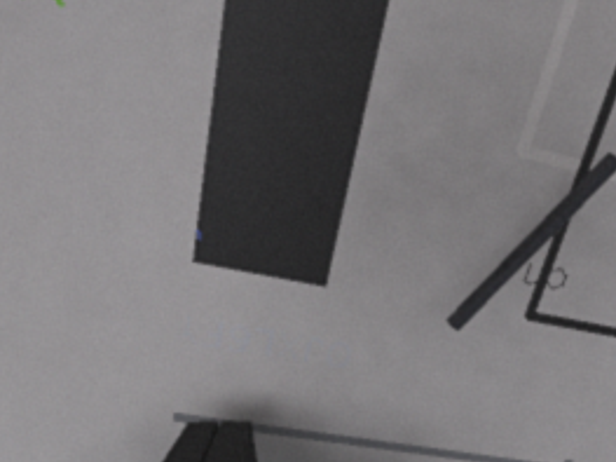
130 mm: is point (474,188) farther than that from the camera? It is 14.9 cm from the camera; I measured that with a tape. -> Yes.
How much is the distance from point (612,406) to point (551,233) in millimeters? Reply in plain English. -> A string stretched from point (612,406) to point (551,233) would measure 72 mm.
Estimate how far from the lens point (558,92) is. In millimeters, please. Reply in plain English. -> Measured from the camera, point (558,92) is 143 mm away.
